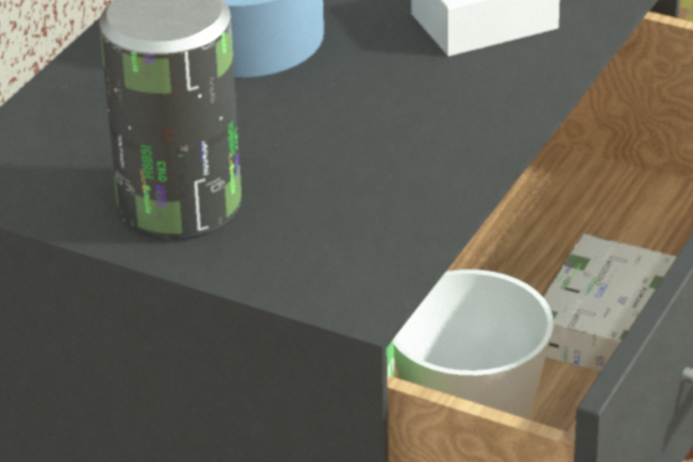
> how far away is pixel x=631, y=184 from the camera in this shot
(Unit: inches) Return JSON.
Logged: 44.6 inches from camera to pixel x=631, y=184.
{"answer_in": 44.6}
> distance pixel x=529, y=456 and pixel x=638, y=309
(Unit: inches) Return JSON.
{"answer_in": 6.5}
